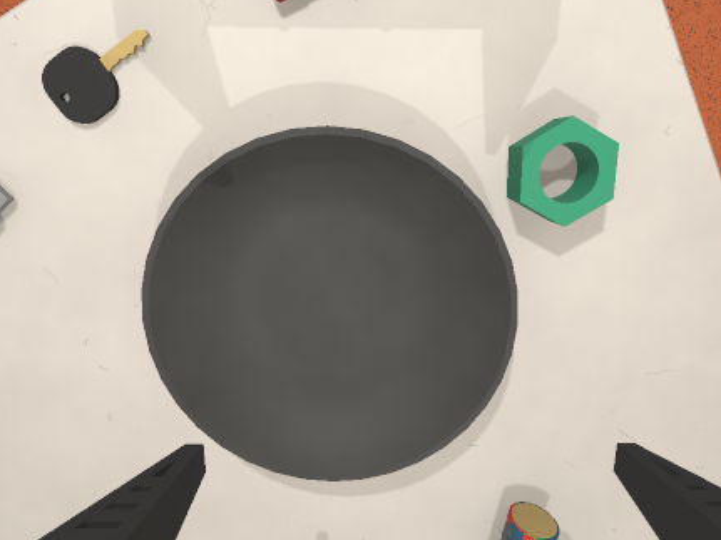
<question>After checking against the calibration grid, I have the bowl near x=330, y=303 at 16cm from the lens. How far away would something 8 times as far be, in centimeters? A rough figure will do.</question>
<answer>128cm</answer>
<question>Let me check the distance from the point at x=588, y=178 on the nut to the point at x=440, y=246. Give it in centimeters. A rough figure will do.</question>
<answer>5cm</answer>
